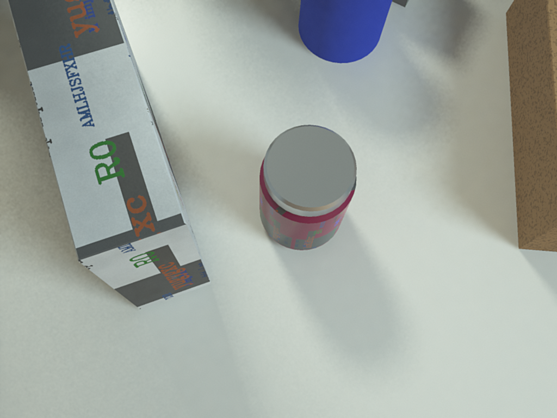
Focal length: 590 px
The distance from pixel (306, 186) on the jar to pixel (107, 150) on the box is 12.8 centimeters.
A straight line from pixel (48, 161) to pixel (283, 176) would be 21.9 centimeters long.
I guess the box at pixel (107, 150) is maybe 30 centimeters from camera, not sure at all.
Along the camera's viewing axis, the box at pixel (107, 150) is 31.4 centimeters out.
